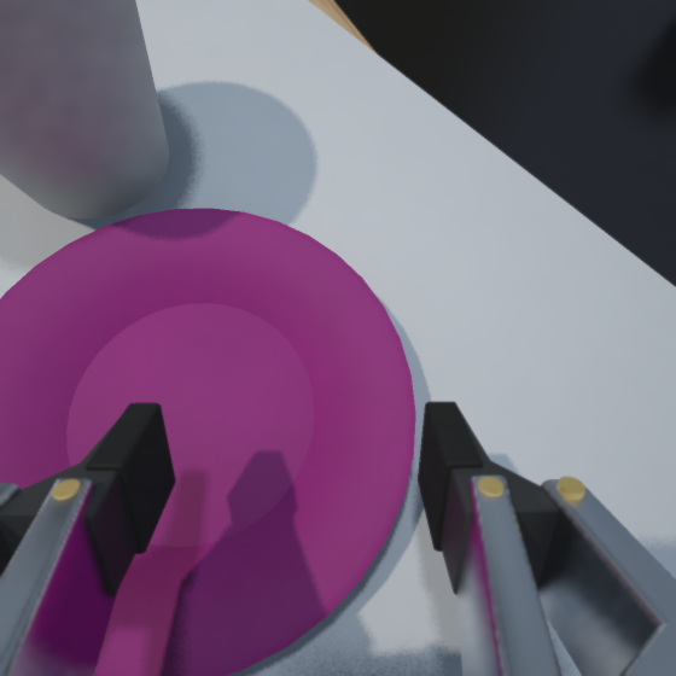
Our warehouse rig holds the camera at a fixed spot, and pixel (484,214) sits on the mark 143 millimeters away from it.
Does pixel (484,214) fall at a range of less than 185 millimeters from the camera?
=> yep
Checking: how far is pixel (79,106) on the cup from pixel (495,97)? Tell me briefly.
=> As the crow flies, pixel (79,106) on the cup to pixel (495,97) is 1110 millimeters.
